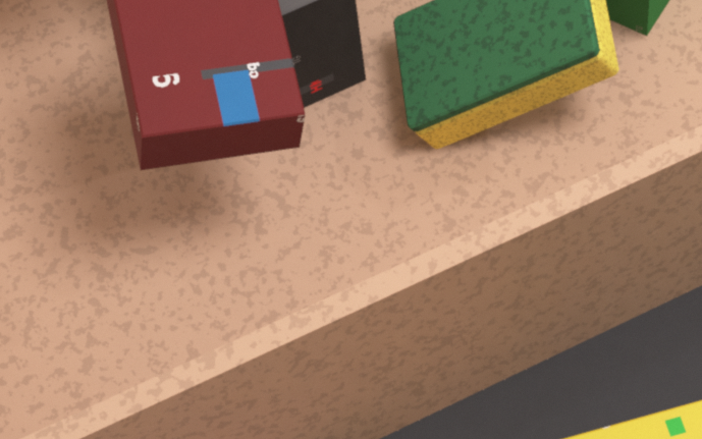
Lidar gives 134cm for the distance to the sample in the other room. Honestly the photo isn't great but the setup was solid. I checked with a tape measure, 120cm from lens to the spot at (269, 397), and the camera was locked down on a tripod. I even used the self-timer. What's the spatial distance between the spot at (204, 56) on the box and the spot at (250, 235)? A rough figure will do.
15cm
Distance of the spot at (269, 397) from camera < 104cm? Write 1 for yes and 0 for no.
0
